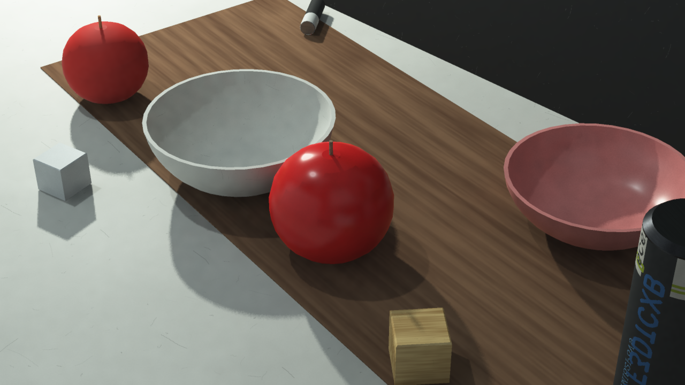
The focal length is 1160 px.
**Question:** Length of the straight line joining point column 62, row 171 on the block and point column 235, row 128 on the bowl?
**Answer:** approximately 6 inches

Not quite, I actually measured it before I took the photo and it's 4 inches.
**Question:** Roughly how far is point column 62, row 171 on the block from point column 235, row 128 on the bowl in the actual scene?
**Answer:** 4 inches

